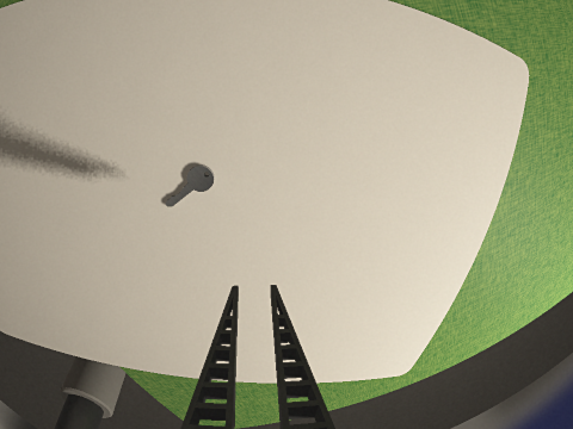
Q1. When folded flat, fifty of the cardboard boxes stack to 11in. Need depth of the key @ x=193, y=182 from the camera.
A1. around 7.9in

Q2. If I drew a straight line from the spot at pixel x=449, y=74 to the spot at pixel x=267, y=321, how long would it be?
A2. around 10.3in

